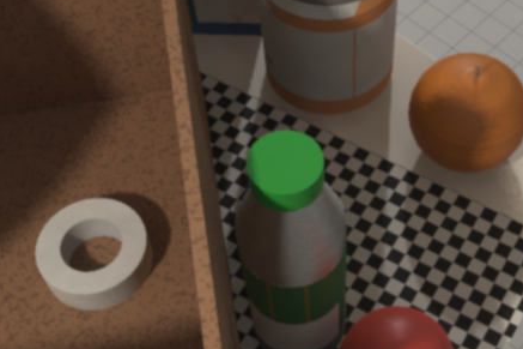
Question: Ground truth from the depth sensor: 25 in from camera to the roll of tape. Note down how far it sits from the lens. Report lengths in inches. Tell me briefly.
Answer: The depth is 25 in.

